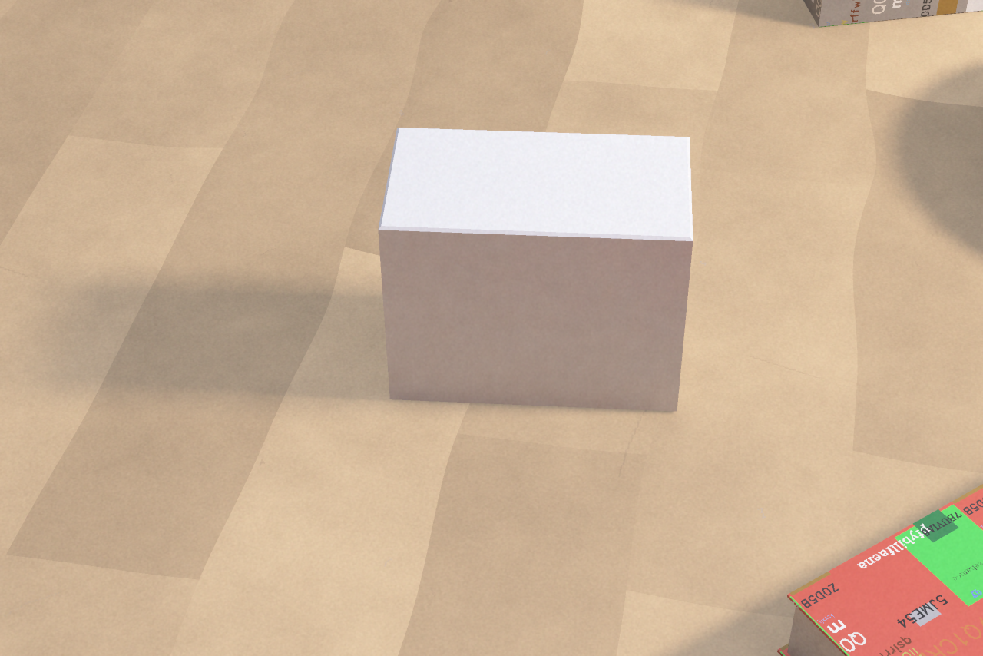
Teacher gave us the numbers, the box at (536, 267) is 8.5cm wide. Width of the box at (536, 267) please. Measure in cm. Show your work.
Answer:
Actual size = 8.5 cm (given)
So the width is 8.5 cm.
